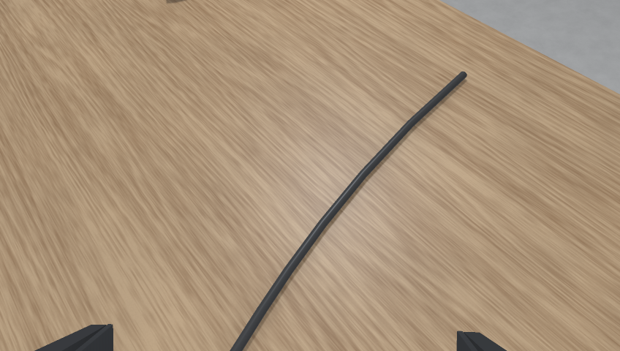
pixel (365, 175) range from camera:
24.4 centimetres.
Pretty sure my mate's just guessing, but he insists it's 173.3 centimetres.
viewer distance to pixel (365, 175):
24.4 centimetres.
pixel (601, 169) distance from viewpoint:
24 centimetres.
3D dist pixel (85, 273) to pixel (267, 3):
23 centimetres.
